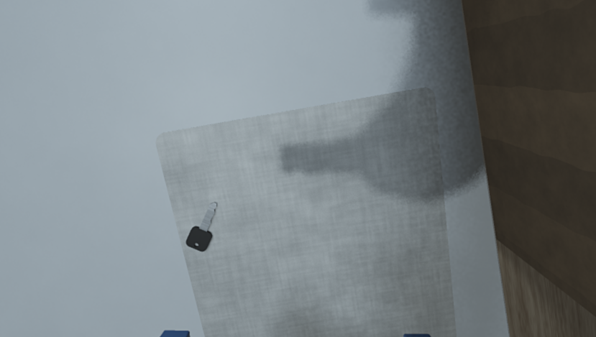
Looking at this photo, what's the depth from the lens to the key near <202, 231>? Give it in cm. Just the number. 37.6
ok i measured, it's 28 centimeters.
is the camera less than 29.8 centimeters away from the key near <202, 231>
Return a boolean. true
